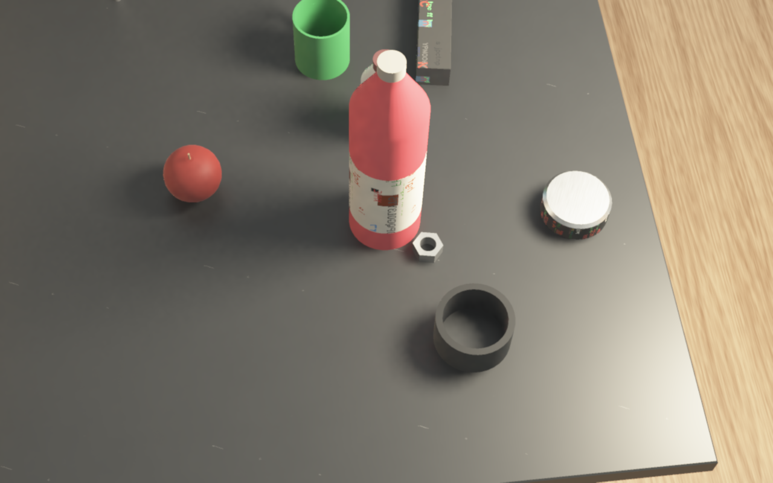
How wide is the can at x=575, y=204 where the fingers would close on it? 0.08 m, roughly.
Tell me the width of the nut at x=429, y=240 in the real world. I'd say 0.04 m.
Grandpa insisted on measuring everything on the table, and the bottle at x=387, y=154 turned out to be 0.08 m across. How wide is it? It's 0.08 m.
